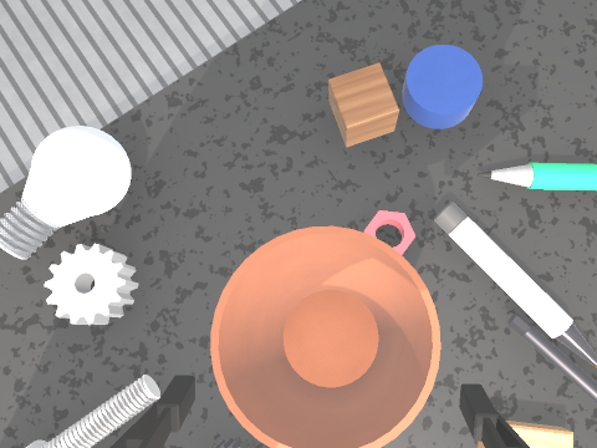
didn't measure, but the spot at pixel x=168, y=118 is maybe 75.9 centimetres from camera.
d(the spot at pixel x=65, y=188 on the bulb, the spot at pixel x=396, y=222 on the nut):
18.1 centimetres
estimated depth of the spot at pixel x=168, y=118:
33.5 centimetres
